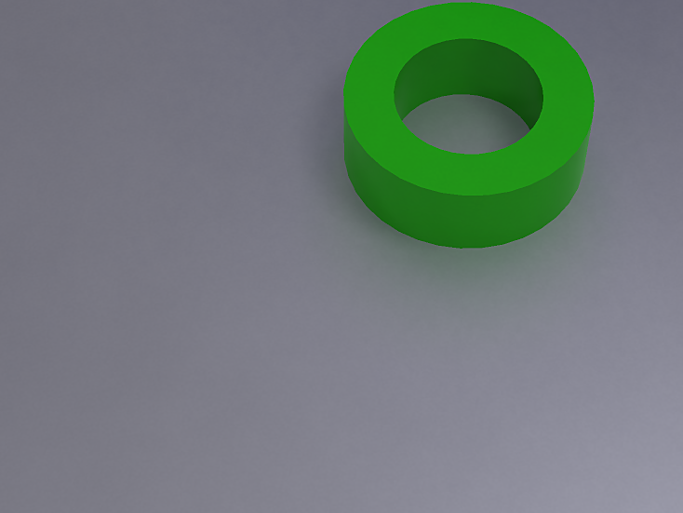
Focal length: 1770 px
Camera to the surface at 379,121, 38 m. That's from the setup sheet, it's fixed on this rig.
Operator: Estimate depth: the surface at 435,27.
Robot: 39.1 cm, roughly.
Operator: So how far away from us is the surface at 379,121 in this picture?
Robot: I think there's been a mix-up: it looks like 37.6 cm, not 38 m.
